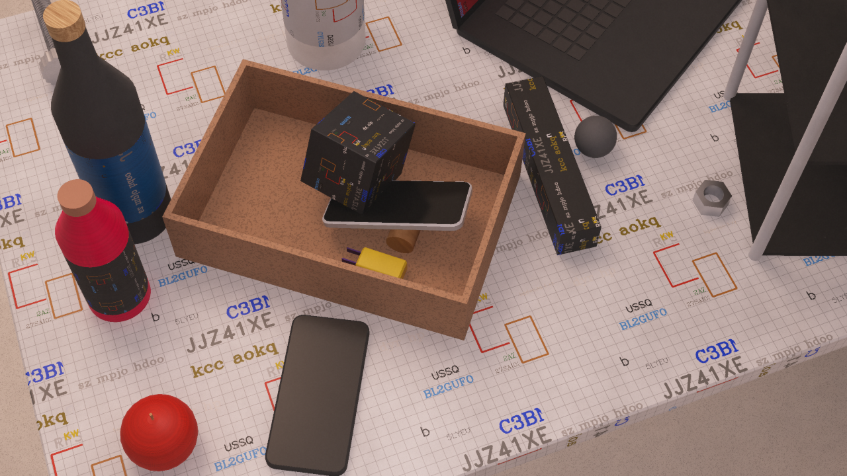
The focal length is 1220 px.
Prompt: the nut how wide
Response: 3.3 centimeters.

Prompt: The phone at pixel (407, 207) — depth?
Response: 119.3 centimeters.

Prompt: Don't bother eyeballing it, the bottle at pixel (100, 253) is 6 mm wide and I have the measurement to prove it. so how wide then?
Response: It looks closer to 6 centimeters, so I'd double-check that 6 mm.

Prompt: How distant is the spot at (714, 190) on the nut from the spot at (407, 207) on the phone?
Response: 31.8 centimeters.

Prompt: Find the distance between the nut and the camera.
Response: 125.1 centimeters.

